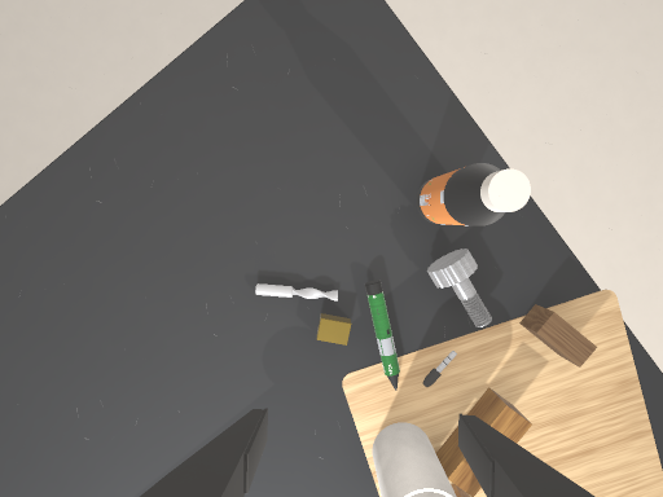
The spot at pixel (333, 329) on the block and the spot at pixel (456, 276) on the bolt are 140 millimeters apart.
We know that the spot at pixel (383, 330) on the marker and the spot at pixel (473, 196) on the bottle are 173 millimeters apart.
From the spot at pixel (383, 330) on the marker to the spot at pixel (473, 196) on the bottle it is 173 millimeters.
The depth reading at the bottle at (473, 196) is 264 millimeters.
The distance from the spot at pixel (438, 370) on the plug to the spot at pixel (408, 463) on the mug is 96 millimeters.
